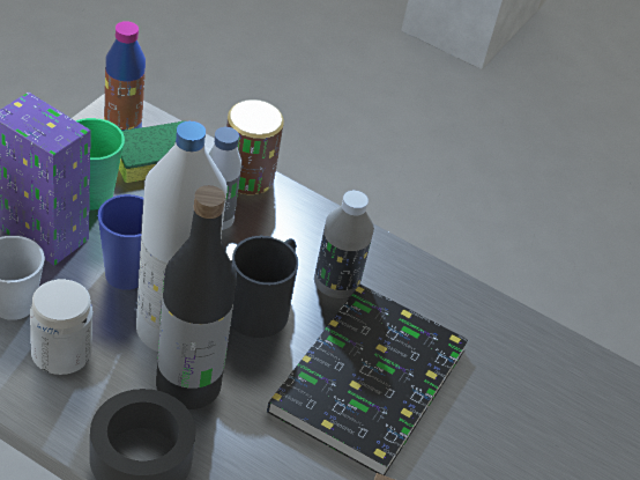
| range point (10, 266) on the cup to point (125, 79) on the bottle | 0.32 meters |
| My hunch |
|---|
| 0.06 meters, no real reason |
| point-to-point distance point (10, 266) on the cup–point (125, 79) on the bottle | 0.32 meters |
